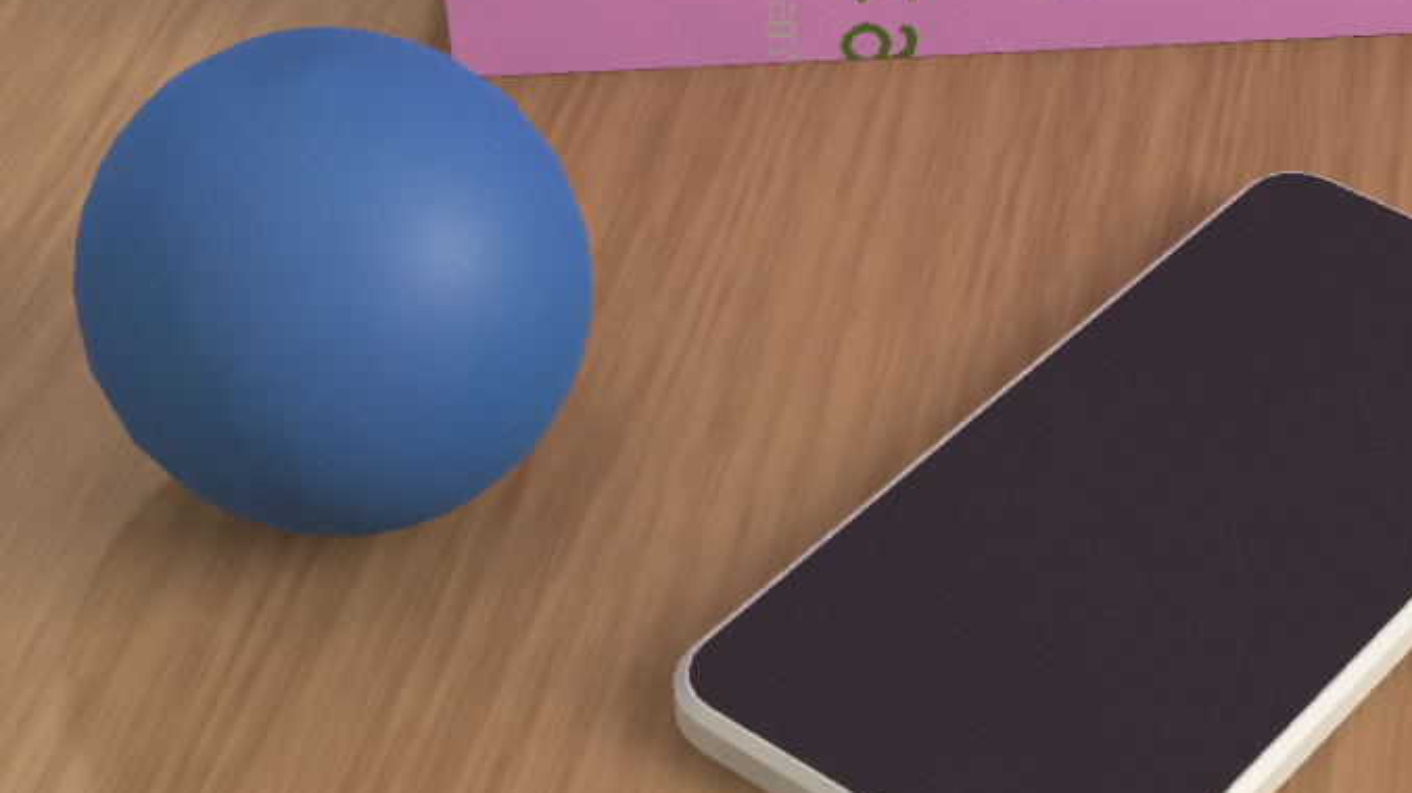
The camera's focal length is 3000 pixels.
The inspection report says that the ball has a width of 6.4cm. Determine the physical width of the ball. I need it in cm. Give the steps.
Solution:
Physical span ≈ 6.4 cm (as stated)
Answer: 6.4 cm
